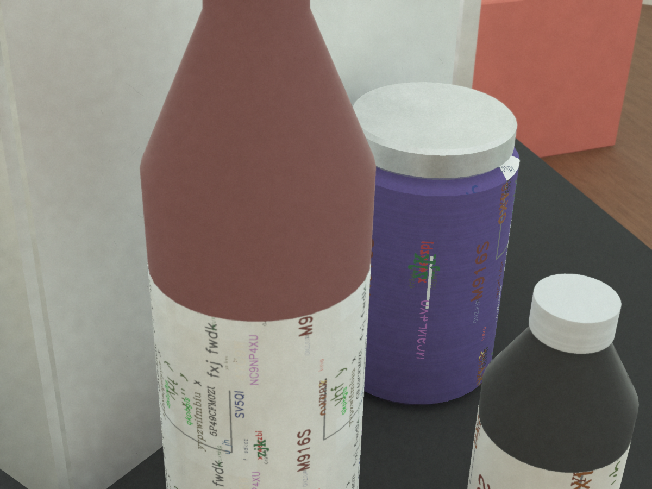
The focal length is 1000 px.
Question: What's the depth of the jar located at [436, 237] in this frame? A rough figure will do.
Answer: 45 cm

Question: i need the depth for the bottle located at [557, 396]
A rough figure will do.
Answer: 35 cm

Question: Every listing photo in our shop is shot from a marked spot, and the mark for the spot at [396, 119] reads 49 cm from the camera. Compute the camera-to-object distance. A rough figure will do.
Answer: 49 cm

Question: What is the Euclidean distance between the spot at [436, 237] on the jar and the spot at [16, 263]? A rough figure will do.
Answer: 19 cm

